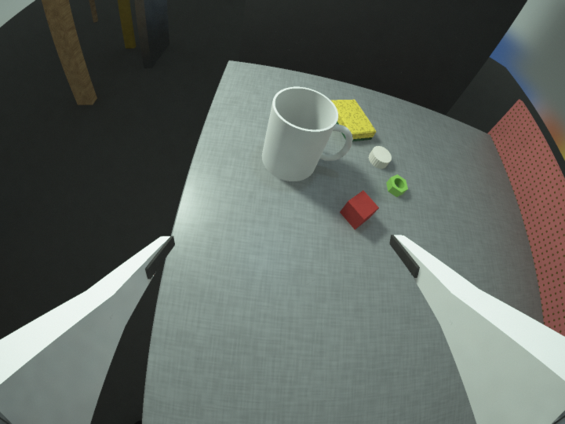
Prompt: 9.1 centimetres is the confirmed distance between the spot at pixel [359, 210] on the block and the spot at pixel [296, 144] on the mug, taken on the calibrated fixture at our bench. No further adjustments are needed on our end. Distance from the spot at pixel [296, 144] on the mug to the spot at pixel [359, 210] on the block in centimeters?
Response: 9.1

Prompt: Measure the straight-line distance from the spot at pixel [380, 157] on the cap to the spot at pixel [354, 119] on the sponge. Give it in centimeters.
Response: 6.3

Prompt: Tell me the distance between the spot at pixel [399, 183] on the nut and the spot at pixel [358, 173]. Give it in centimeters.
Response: 5.6

